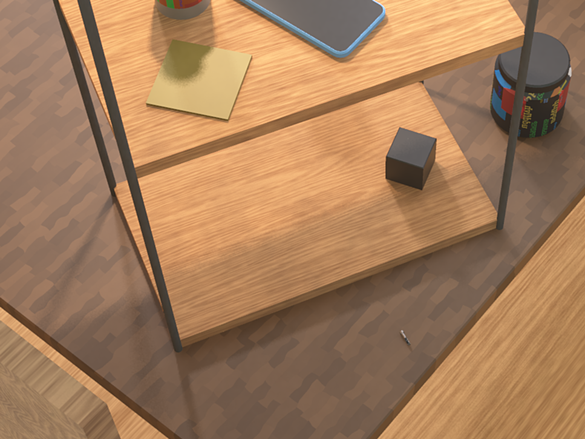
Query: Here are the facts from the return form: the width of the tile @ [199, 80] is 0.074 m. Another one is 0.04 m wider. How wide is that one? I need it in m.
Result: 0.114 m
